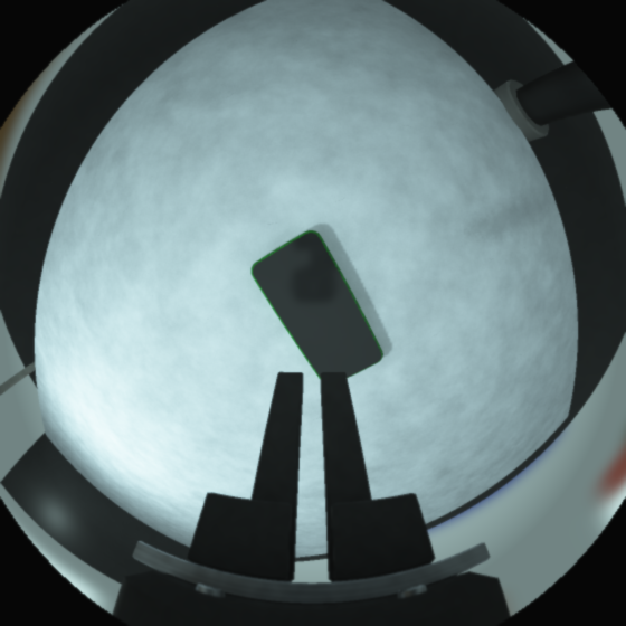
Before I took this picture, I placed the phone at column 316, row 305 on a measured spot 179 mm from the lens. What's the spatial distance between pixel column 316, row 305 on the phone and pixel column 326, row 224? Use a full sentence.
A straight line from pixel column 316, row 305 on the phone to pixel column 326, row 224 would be 65 mm long.
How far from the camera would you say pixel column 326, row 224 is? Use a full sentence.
Pixel column 326, row 224 sits 167 mm from the camera.
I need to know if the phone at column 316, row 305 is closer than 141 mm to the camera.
no
